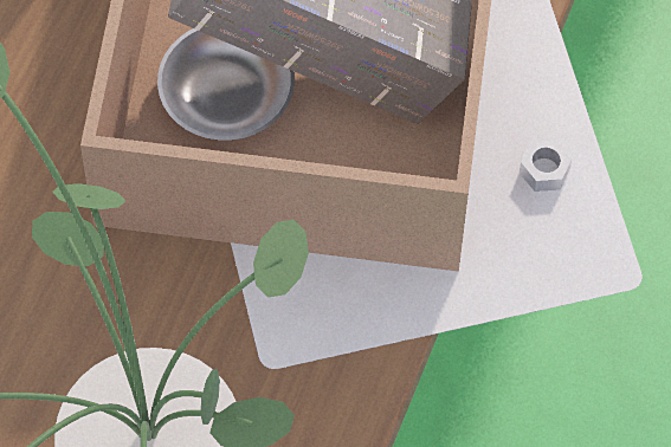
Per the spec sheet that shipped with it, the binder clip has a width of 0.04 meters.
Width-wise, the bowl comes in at 0.09 meters.
